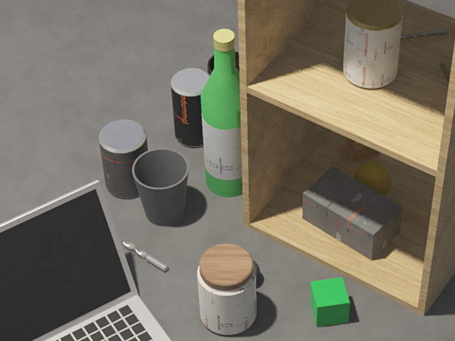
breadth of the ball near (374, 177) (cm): 5
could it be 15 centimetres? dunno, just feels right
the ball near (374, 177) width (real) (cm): 5
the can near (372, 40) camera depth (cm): 162
